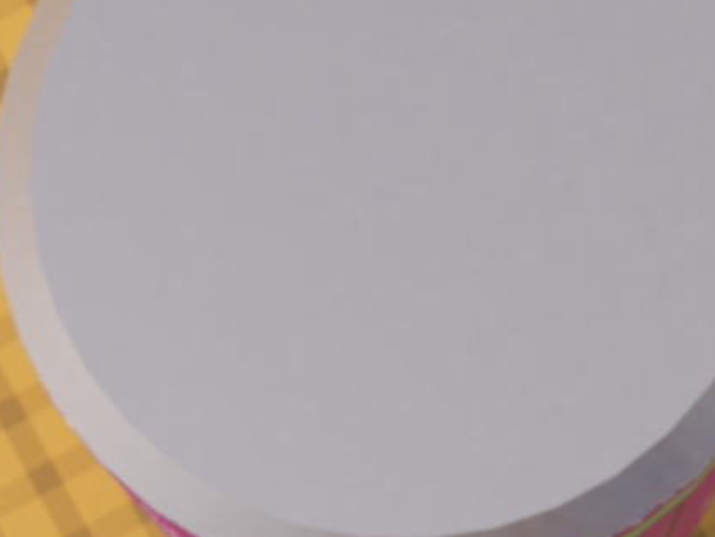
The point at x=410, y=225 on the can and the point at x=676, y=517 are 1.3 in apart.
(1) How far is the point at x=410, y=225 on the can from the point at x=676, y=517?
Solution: 1.3 in
